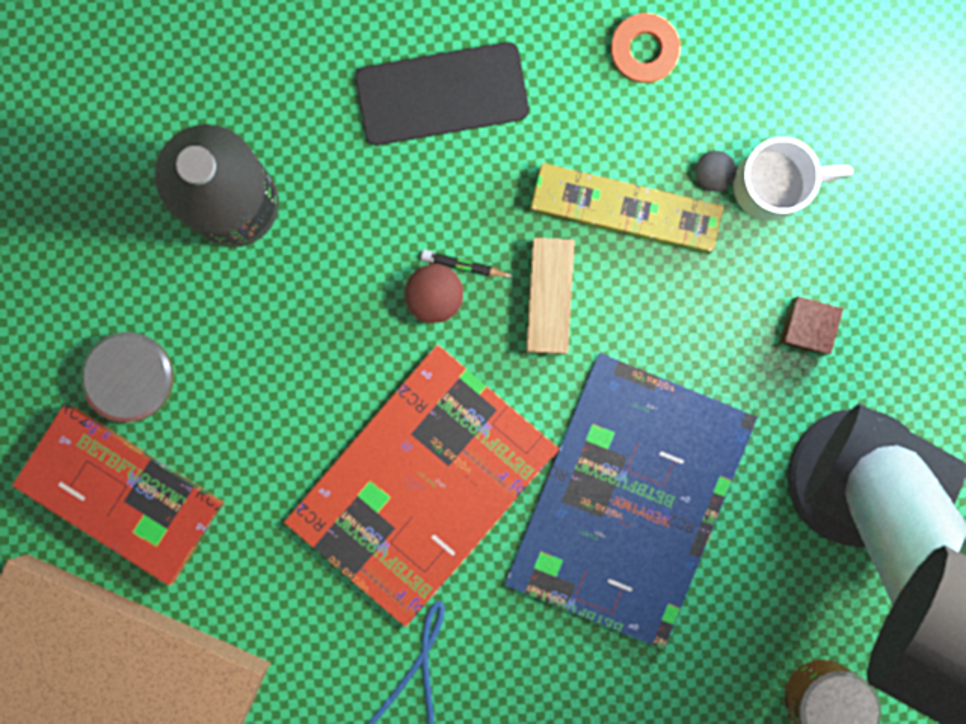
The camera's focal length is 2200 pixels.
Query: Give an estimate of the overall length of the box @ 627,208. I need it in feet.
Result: 0.6
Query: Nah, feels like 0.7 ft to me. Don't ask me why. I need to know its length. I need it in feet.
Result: 0.6
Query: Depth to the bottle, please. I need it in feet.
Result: 6
